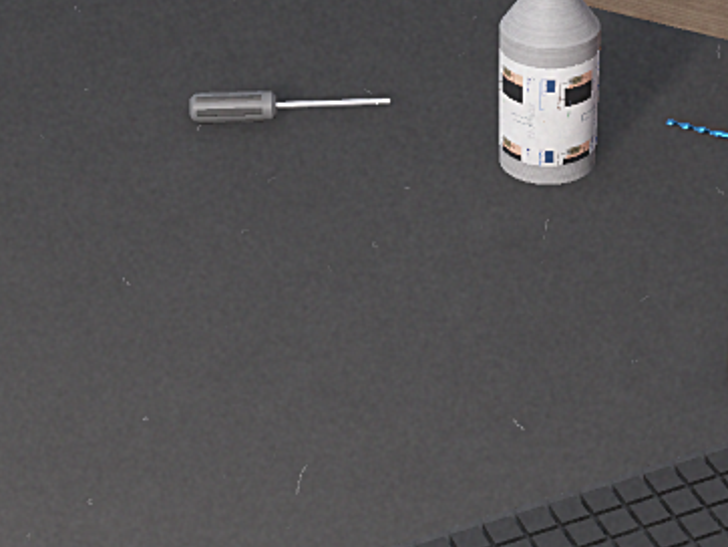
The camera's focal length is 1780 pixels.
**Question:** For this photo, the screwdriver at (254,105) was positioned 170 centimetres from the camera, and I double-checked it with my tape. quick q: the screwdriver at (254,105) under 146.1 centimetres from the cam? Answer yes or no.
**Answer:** No.

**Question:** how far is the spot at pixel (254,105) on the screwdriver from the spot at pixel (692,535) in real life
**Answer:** 69.1 centimetres.

